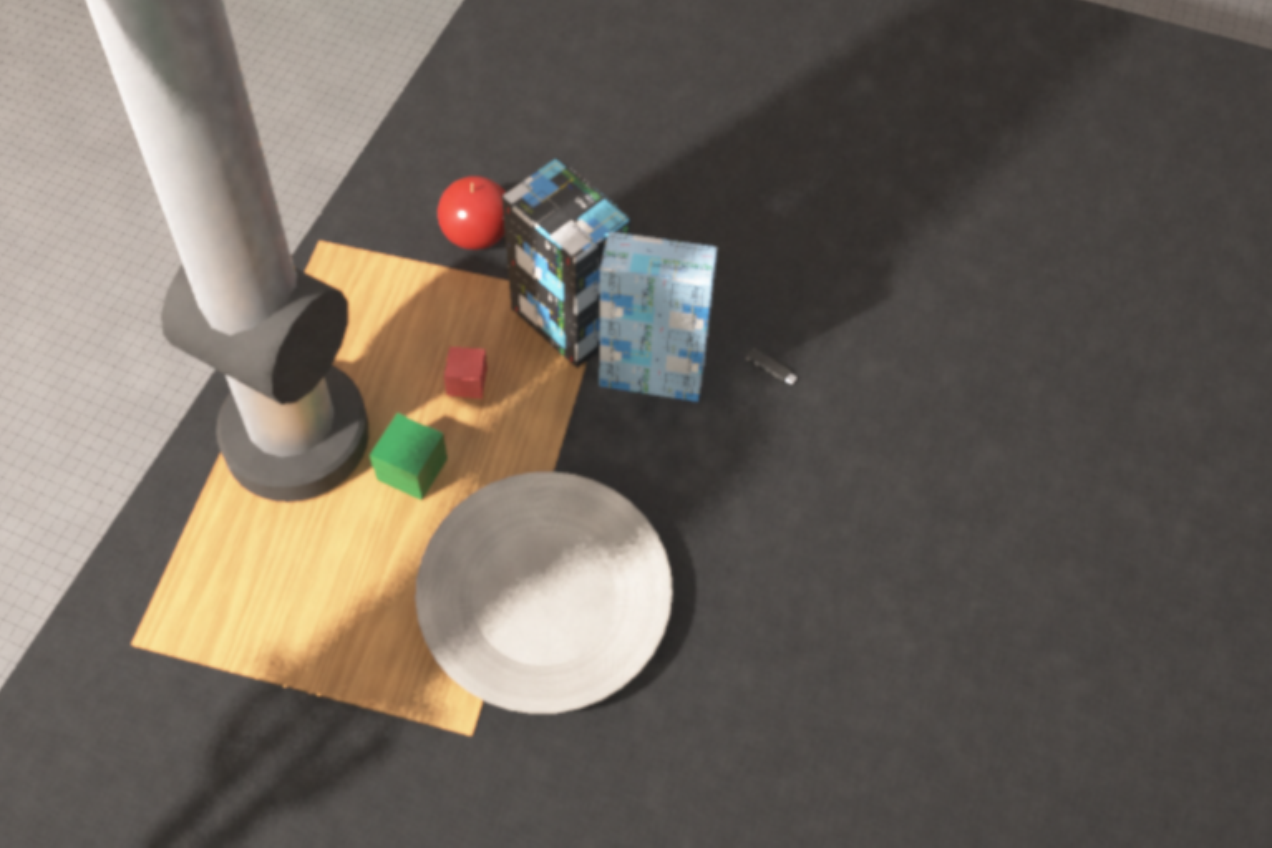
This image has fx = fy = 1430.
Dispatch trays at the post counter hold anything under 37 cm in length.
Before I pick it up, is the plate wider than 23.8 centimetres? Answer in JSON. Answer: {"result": false}
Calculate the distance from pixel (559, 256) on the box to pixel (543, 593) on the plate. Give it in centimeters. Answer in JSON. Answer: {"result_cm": 27}
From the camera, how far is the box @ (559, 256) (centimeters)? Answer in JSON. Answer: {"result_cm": 116.4}
